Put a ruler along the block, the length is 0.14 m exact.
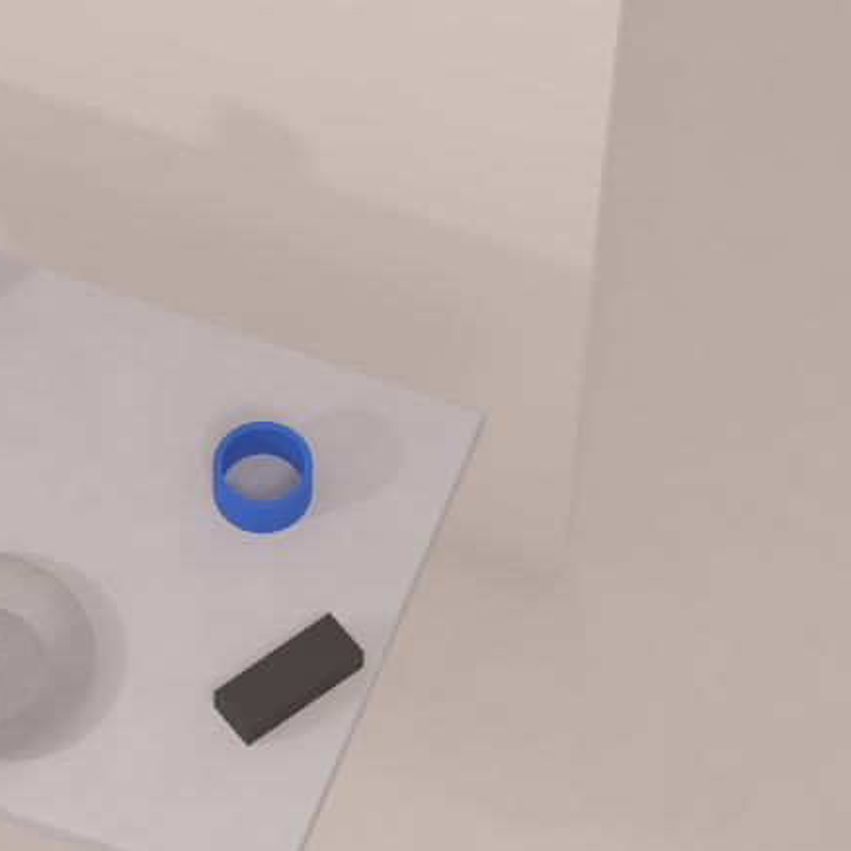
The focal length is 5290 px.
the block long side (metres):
0.14
